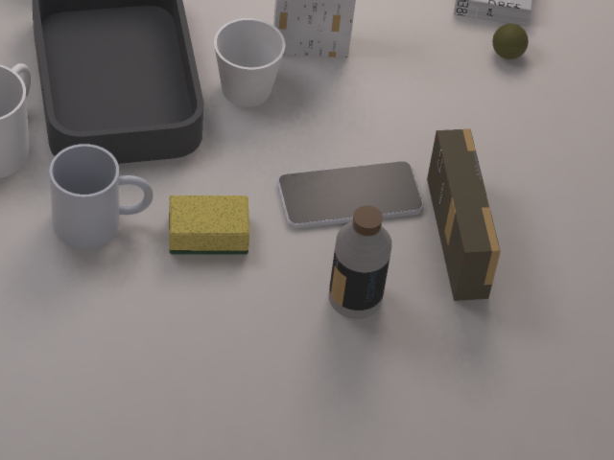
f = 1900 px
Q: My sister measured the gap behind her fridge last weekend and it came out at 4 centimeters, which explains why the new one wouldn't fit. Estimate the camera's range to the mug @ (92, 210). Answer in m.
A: Looks like 2.01 m.
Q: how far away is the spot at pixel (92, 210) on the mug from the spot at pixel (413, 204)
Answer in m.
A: They're about 0.36 m apart.
